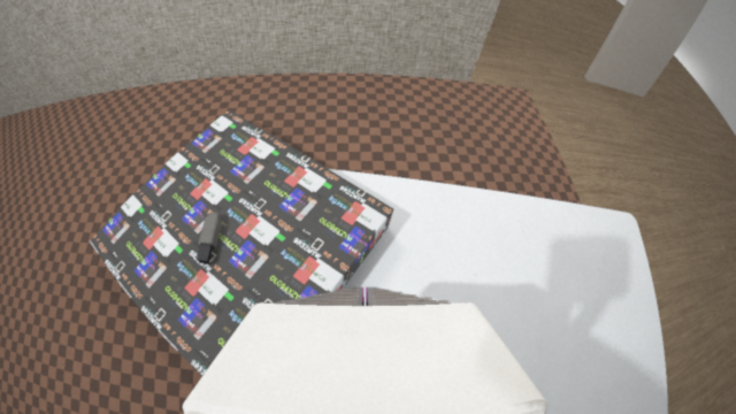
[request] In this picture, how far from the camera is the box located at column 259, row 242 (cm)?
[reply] 21.6
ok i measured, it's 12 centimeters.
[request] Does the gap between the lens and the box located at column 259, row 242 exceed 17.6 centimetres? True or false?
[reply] False.
